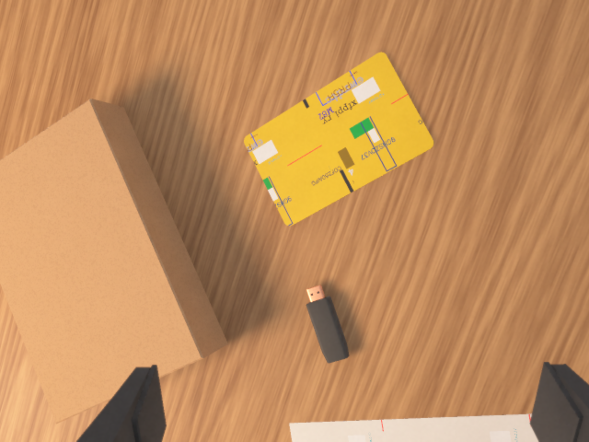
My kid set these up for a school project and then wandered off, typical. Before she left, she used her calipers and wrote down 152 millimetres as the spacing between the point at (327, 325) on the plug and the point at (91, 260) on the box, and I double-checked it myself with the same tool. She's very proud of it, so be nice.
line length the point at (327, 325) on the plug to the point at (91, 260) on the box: 152 millimetres.
